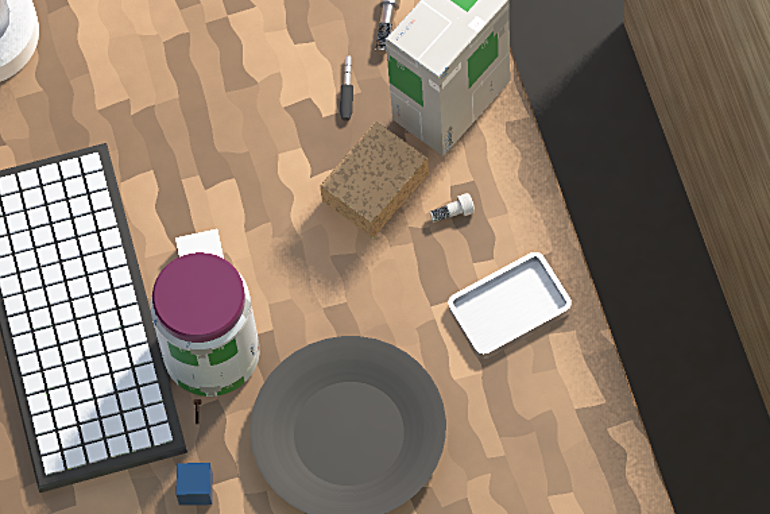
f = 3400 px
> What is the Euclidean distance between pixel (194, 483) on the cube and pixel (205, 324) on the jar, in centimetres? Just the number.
15
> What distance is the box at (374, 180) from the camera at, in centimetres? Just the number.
299
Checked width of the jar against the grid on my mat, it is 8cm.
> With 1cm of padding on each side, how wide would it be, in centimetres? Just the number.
10
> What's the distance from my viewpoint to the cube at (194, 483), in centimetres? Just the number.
281
